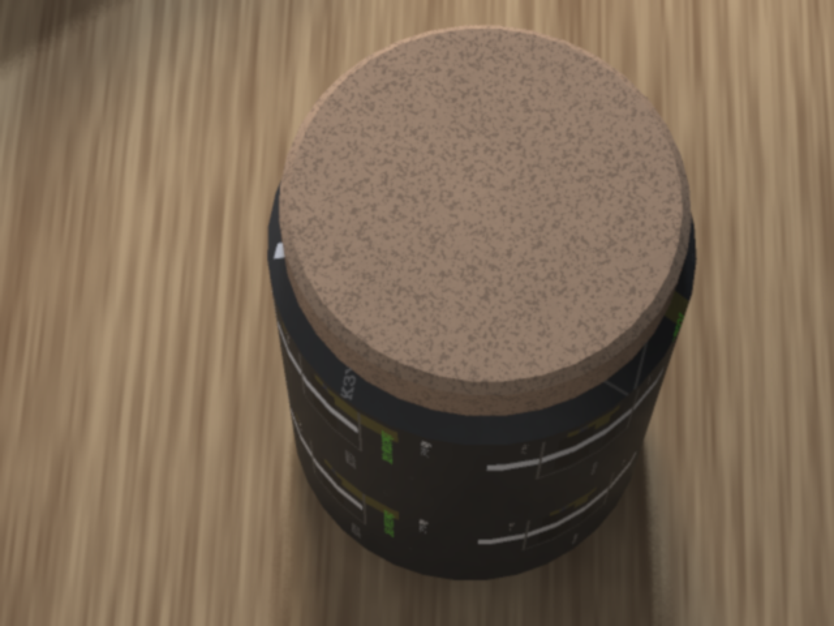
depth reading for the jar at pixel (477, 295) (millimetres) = 375
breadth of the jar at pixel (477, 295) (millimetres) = 85
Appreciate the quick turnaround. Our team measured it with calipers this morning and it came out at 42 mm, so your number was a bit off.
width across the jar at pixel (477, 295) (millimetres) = 42
